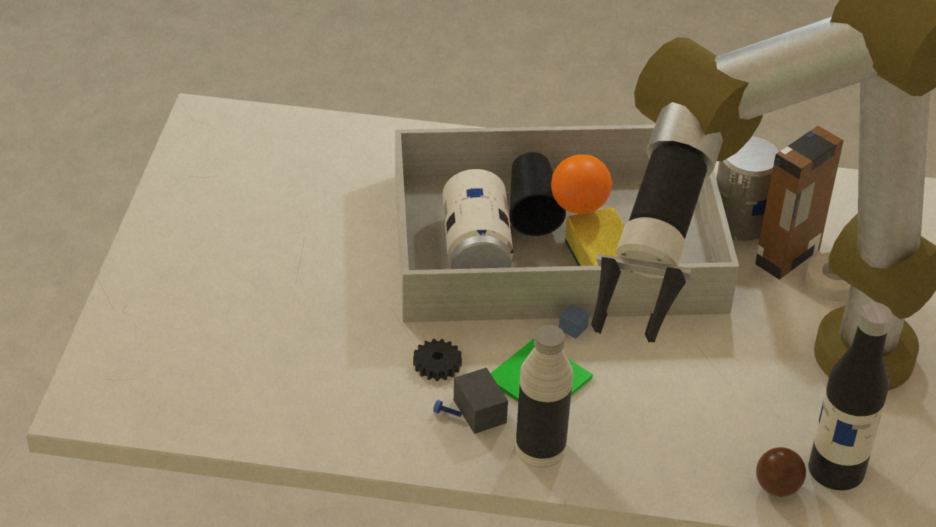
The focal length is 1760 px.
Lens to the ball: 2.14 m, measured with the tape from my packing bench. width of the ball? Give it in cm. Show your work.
Distance from the camera ≈ 214.0 cm (from the question)
Edges: (756, 472), (805, 472)
Span in pixels = 805 - 756 = 49 px
Actual span = distance from the camera · span in pixels / focal length = 214.0 · 49 / 1760 = 6.0 cm
